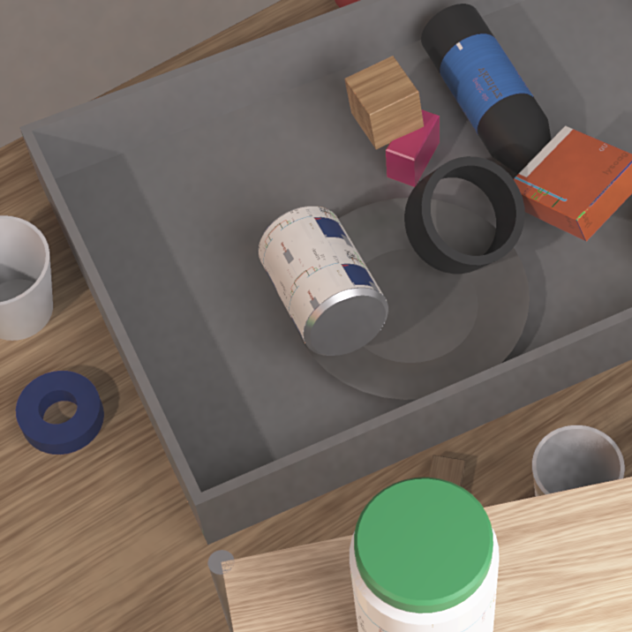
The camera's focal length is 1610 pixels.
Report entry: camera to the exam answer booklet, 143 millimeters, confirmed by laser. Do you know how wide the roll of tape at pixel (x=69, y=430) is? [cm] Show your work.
Distance from the camera ≈ 132.5 cm
Edge pixels: (22, 431), (97, 394)
Span in the image = √((97 - 22)² + (431 - 394)²) = 84 px
Real span = distance from the camera · span in the image / focal length = 132.5 · 84 / 1610 = 6.9 cm
